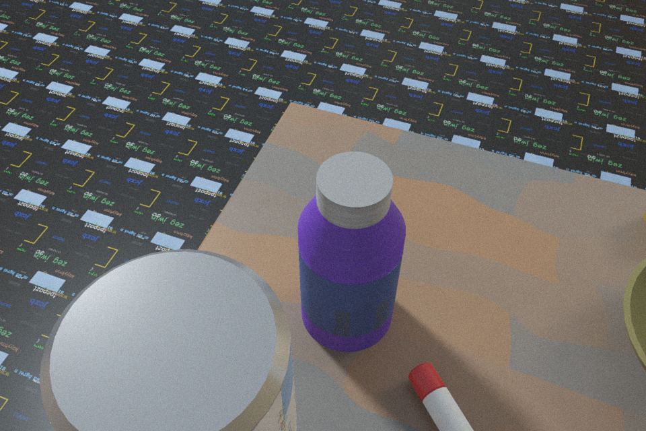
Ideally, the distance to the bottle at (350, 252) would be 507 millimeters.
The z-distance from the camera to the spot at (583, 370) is 299 millimeters.
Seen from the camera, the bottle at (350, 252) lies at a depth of 249 millimeters.
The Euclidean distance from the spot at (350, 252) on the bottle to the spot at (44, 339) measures 1009 millimeters.
